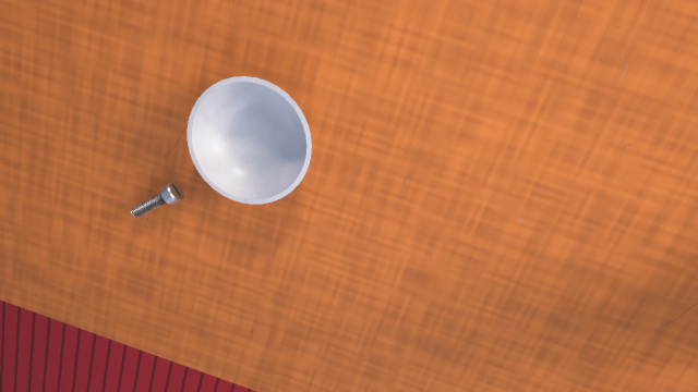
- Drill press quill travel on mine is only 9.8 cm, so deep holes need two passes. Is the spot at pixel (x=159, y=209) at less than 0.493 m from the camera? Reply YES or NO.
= YES
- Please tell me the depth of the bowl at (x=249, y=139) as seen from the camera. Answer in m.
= 0.282
